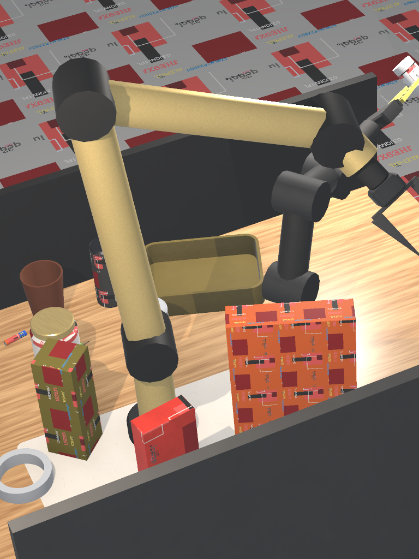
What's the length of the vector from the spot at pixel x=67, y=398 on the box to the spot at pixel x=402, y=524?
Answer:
61 centimeters
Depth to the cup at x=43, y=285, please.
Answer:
273 centimeters
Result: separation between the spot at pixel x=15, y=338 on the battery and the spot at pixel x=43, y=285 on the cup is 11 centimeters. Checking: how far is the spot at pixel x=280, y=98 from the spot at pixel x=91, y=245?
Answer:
186 centimeters
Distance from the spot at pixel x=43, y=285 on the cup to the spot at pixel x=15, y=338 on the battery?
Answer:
11 centimeters
